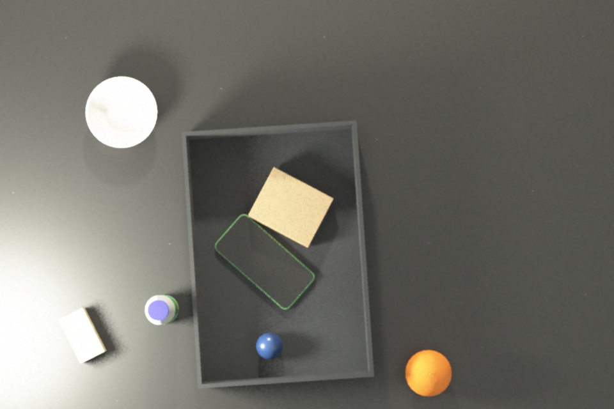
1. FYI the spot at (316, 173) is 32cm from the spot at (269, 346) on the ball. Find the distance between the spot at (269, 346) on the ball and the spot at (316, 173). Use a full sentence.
Measured point to point, the spot at (269, 346) on the ball and the spot at (316, 173) are 32cm apart.
